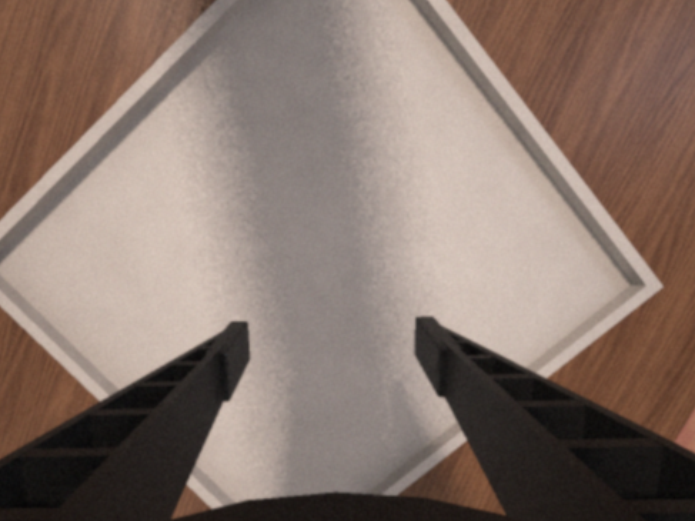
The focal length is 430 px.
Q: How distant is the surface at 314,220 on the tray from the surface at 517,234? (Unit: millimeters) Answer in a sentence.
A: A straight line from the surface at 314,220 on the tray to the surface at 517,234 would be 120 mm long.
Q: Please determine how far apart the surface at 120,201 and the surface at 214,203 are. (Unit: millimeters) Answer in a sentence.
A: The vector from the surface at 120,201 to the surface at 214,203 has a length of 55 mm.
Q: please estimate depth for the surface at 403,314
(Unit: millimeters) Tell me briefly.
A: The surface at 403,314 is at a depth of 265 mm.
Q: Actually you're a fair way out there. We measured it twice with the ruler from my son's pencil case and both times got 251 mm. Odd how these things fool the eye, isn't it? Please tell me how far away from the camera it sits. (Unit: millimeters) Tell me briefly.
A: The surface at 403,314 is at a depth of 251 mm.
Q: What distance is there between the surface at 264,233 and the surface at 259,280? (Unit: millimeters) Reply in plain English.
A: Straight-line distance, the surface at 264,233 to the surface at 259,280: 27 mm.
